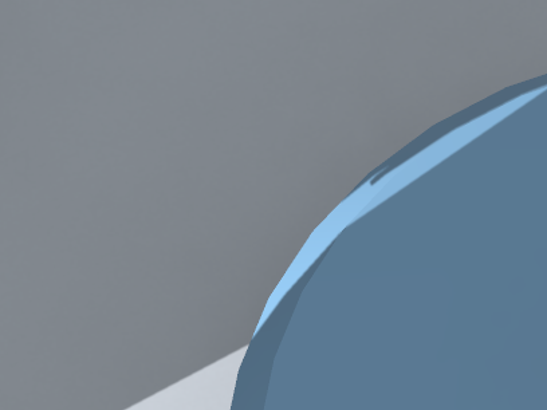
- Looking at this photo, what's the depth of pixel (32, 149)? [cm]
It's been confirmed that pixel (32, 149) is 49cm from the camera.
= 49
